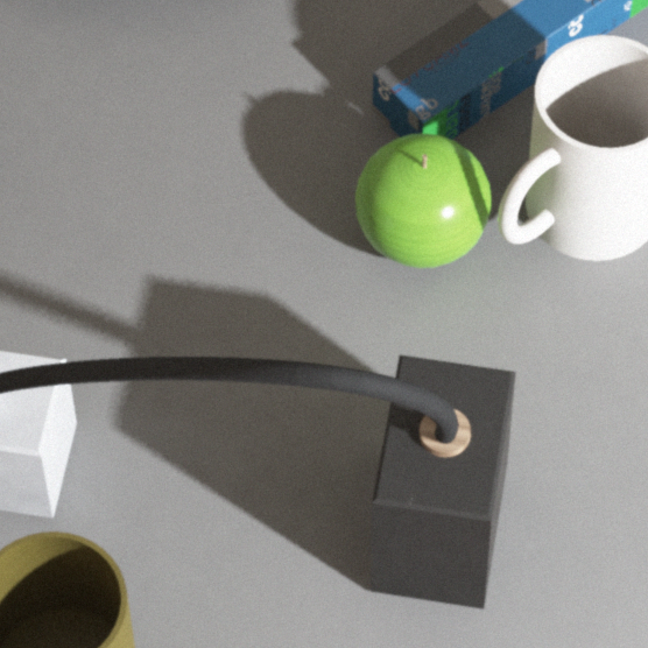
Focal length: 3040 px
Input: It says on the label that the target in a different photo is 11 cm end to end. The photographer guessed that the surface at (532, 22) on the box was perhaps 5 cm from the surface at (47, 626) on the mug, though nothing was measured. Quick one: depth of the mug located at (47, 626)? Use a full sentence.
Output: The distance from the camera to the mug located at (47, 626) is 156 cm.
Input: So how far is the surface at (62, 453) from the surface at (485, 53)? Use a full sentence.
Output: The segment joining the surface at (62, 453) and the surface at (485, 53) has a length of 33 cm.
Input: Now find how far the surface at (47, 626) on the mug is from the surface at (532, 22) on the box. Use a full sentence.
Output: A string stretched from the surface at (532, 22) on the box to the surface at (47, 626) on the mug would measure 44 cm.
